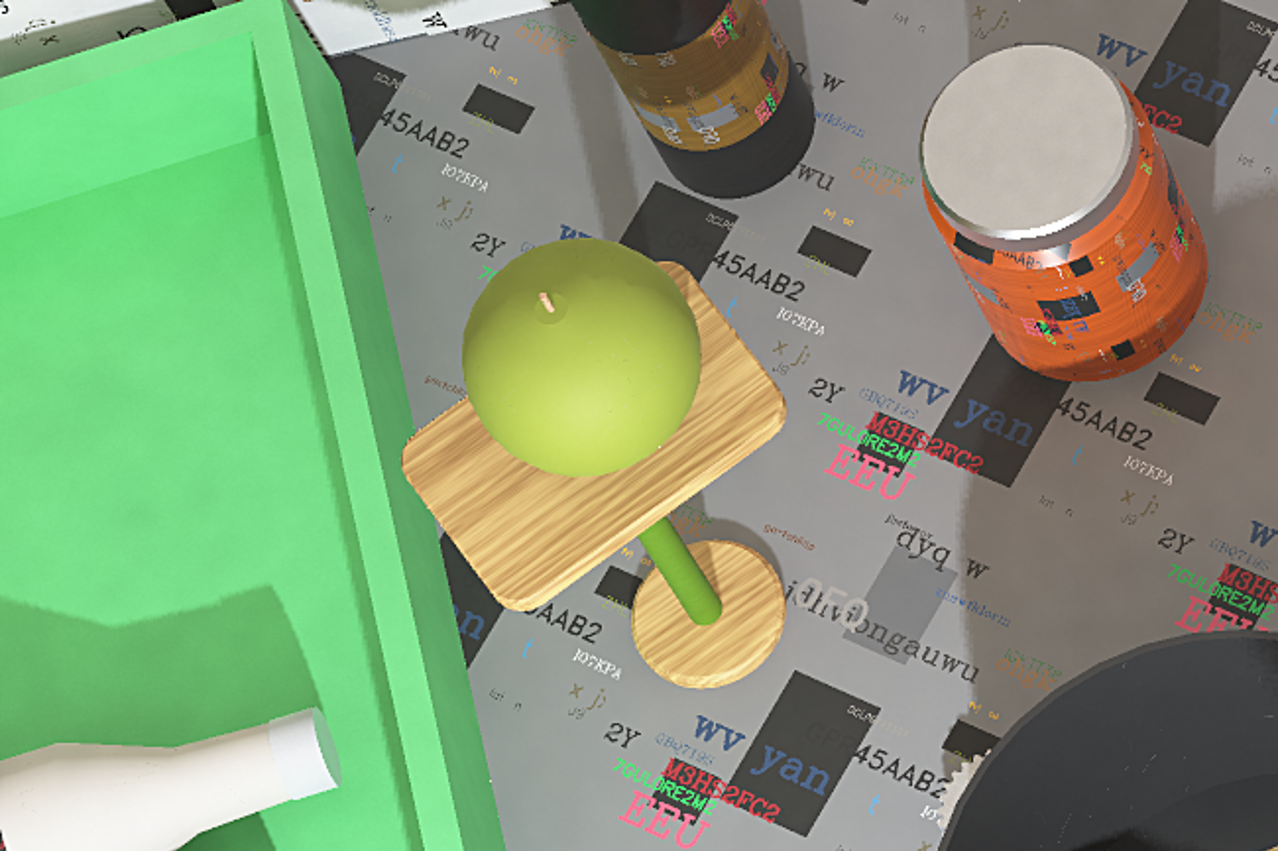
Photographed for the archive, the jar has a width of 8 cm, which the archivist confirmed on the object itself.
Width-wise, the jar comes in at 8 cm.
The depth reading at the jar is 298 cm.
